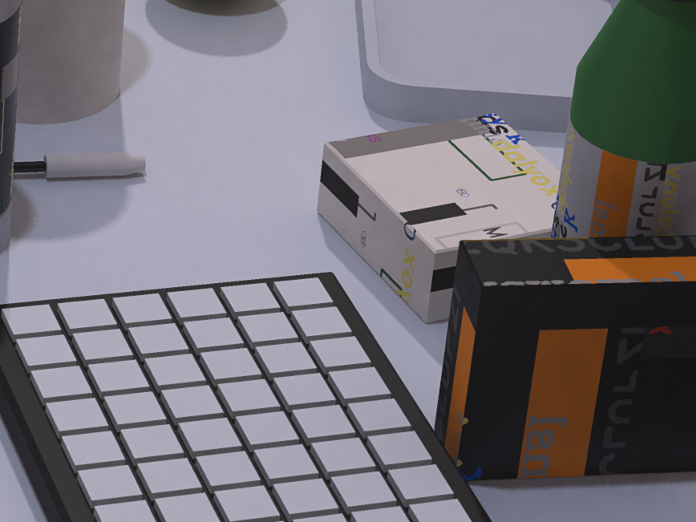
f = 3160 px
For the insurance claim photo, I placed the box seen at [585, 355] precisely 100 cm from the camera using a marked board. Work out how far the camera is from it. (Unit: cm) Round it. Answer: 100 cm.
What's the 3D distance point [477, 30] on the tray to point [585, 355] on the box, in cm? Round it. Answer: 32 cm.
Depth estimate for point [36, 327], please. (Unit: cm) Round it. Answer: 104 cm.
